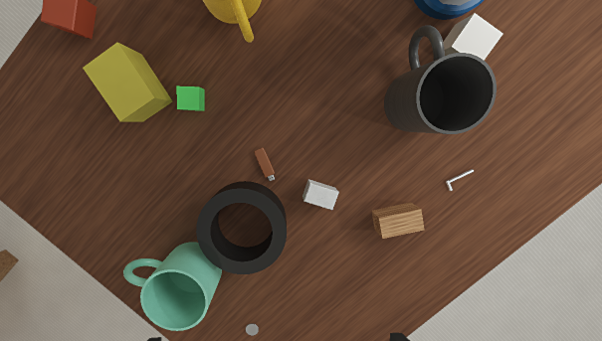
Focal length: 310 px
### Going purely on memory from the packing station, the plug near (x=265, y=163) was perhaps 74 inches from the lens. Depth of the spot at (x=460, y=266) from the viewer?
17 inches

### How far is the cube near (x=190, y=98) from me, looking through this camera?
14 inches

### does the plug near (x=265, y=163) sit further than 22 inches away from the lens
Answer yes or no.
No

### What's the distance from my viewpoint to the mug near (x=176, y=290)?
16 inches

